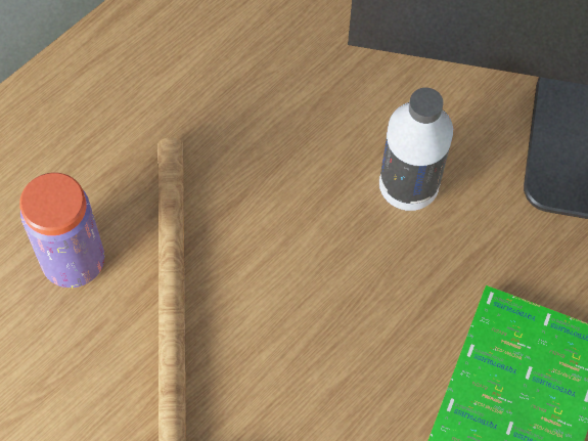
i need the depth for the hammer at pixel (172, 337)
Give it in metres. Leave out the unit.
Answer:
1.193
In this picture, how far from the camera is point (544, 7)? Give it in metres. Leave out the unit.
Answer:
1.115
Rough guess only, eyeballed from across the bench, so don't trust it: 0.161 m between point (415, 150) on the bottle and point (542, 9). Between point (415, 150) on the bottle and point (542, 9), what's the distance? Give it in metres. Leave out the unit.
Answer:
0.169
